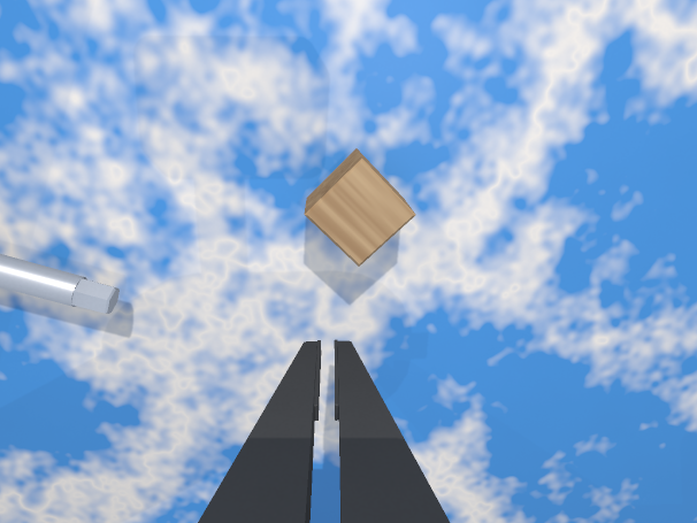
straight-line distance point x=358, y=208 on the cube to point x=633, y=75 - 0.091 m
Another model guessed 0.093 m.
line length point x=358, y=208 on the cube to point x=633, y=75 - 0.091 m
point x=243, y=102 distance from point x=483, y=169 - 0.075 m
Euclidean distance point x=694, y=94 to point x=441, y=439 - 0.143 m
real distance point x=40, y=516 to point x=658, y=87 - 0.271 m
